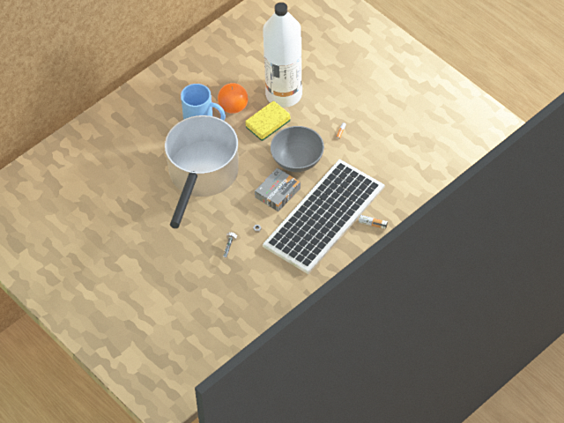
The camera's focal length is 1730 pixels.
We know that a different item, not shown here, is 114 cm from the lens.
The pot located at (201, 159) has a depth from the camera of 411 cm.
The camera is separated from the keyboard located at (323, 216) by 399 cm.
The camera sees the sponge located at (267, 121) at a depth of 415 cm.
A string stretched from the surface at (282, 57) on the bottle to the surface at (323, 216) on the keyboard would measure 39 cm.
